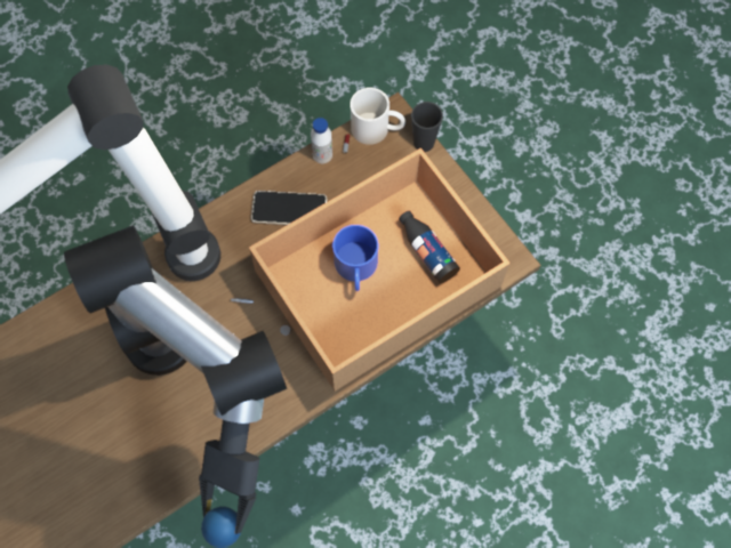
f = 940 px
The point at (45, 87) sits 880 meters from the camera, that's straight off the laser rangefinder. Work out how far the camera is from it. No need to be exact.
That 880 meters doesn't fit this picture. I'd estimate 3 meters.
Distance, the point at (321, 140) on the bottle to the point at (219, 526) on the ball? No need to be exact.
Roughly 0.8 meters.
